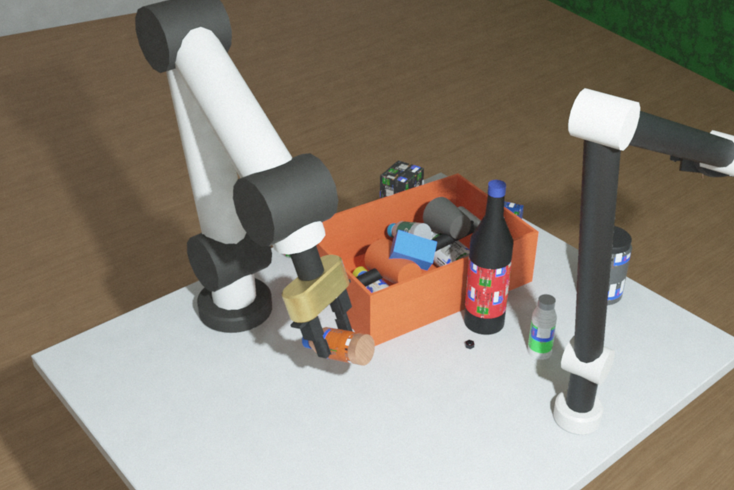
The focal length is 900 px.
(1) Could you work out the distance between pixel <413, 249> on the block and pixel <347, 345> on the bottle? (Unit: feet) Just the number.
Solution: 1
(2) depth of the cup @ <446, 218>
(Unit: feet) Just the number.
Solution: 5.7
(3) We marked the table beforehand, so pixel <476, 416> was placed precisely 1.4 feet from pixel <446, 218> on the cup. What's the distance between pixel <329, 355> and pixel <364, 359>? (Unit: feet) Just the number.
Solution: 0.2
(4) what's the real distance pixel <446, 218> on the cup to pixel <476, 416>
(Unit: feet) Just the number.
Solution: 1.4
